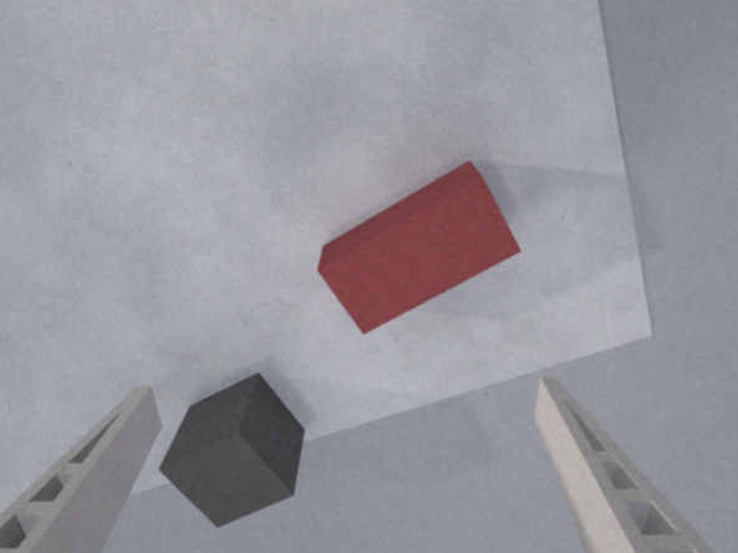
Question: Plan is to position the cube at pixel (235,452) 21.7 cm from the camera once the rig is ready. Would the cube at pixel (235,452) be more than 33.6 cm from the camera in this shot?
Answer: No

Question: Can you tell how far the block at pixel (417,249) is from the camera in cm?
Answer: 19.3 cm

